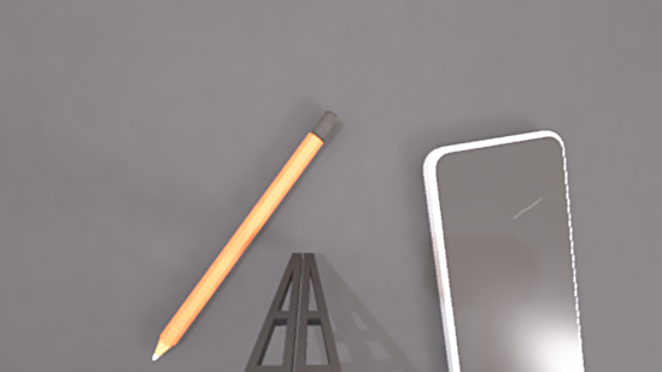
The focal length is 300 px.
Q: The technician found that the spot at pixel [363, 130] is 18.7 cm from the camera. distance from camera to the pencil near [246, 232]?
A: 17.2 cm
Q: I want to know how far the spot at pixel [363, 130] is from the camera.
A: 18.7 cm
